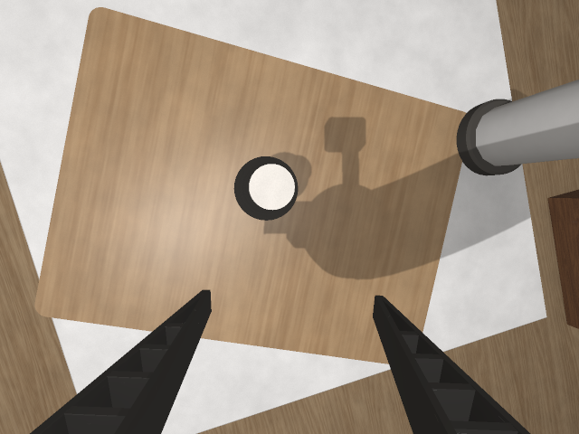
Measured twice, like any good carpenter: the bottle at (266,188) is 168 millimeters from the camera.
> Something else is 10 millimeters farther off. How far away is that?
That comes to 178 millimeters.
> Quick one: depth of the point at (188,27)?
274 millimeters from the camera.
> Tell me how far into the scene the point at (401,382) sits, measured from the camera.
Depth: 78 millimeters.
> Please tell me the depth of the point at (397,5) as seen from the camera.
300 millimeters.
